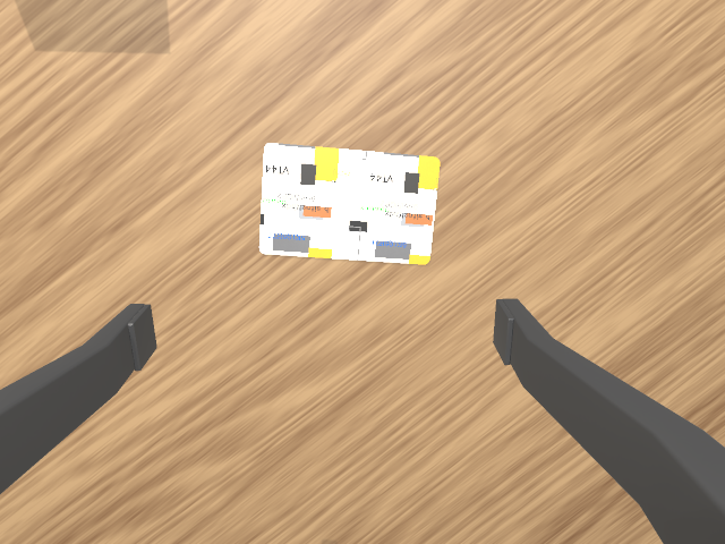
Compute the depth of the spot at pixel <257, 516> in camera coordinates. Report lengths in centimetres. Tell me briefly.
Depth: 30.3 centimeters.
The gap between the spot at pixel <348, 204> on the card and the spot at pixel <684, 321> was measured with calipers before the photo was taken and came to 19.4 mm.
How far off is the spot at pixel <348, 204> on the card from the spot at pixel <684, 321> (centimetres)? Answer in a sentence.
Roughly 19.4 centimeters. The 19.4 mm figure must have the wrong number or unit.
